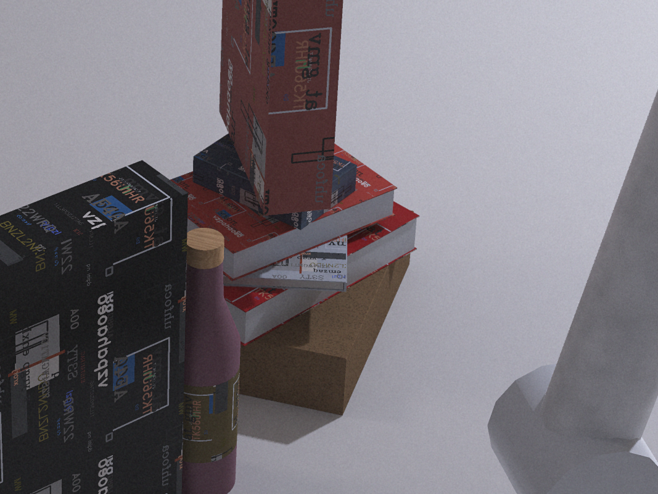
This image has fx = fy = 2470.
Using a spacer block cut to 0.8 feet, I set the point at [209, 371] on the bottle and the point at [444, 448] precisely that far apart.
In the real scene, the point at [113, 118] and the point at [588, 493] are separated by 2.7 feet, point to point.
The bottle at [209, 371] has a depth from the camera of 6.1 feet.
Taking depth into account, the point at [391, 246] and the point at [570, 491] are 1.4 feet apart.
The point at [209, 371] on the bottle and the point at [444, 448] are 0.8 feet apart.
